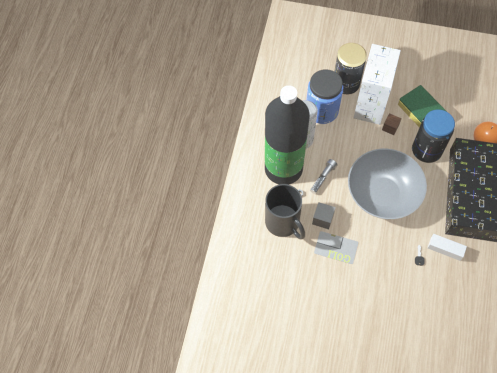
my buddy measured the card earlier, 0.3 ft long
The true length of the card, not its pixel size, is 0.3 ft.
